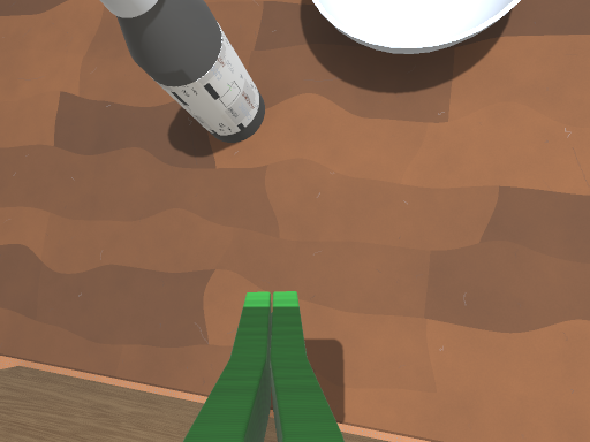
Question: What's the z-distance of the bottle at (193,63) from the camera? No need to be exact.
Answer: 0.2m

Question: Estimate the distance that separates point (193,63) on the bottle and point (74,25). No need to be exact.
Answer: 0.22m

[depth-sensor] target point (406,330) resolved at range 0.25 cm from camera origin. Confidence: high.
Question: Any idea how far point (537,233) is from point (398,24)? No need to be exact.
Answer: 0.17m

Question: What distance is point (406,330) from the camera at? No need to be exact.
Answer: I think there's been a mix-up: it looks like 0.25m, not 0.25 cm.

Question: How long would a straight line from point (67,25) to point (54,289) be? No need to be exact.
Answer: 0.23m

